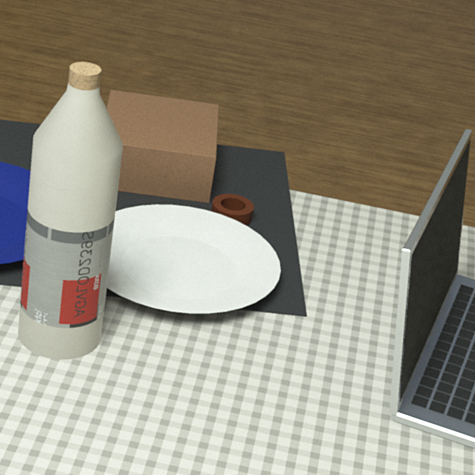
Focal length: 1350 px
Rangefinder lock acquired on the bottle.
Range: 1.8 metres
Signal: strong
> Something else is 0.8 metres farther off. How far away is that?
2.6 metres.
